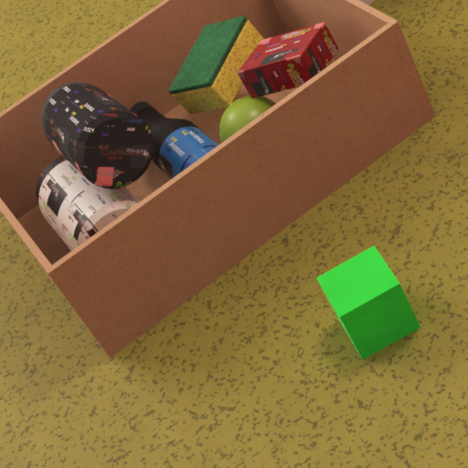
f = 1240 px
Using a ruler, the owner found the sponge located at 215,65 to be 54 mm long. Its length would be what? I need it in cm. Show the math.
Actual size = 5.4 cm (given)
So the length is 5.4 cm.
